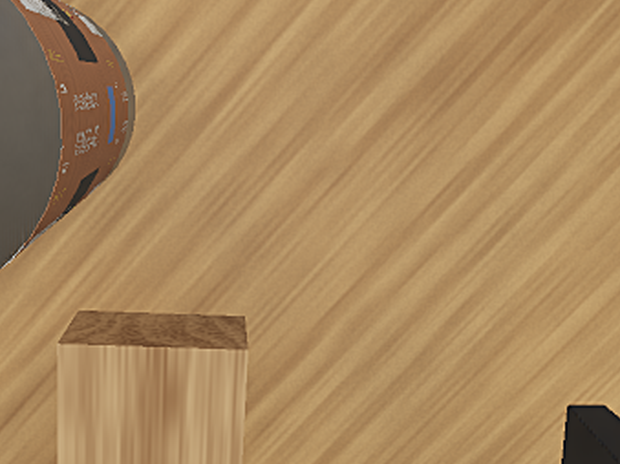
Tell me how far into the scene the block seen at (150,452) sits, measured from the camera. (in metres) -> 0.168 meters
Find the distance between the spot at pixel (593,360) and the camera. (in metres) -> 0.203 meters
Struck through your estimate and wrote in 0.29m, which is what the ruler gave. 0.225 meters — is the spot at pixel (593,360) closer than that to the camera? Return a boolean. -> false
